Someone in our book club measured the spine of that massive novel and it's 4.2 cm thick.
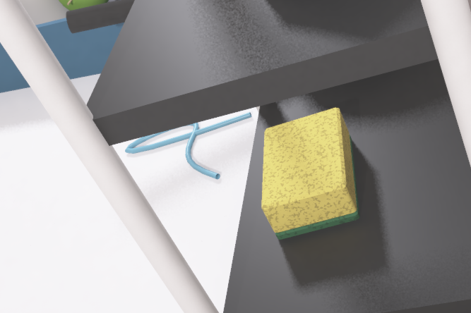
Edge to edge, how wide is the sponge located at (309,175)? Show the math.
Distance from the camera ≈ 55.1 cm
Edge pixels: (263, 185), (354, 161)
Apparent span = √((354 − 263)² + (185 − 161)²) = 94 px
Focal length ≈ 780 px
True span = distance from the camera × apparent span ÷ focal length = 55.1 × 94 ÷ 780 = 6.6 cm
